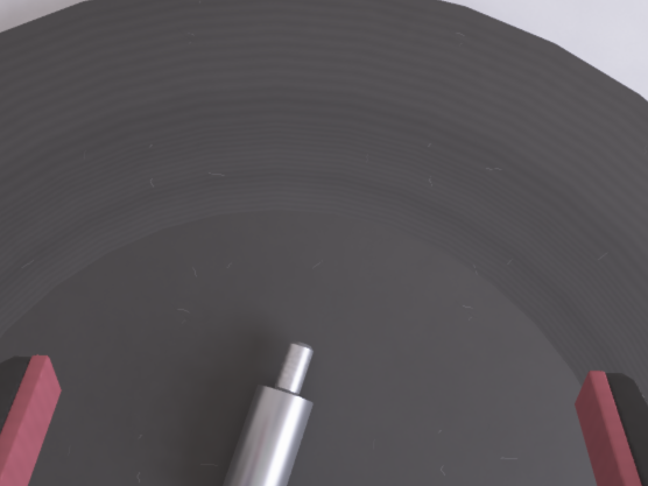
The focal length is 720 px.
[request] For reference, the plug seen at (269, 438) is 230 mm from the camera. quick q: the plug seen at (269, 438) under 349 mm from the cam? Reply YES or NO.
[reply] YES.
